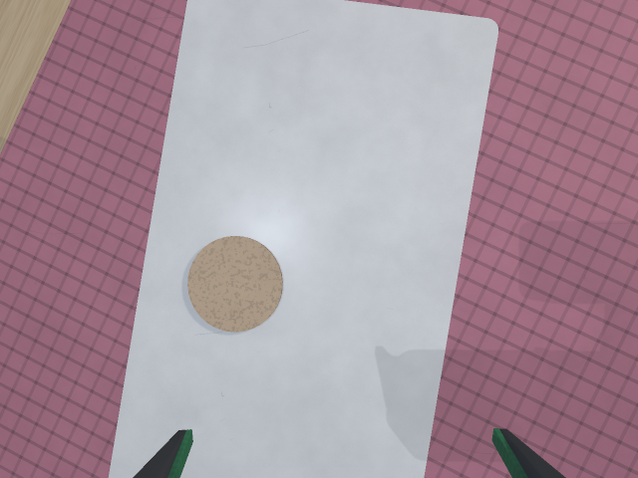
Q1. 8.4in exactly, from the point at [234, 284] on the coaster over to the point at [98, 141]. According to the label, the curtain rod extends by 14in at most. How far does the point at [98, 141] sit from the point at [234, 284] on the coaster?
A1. 8.4in

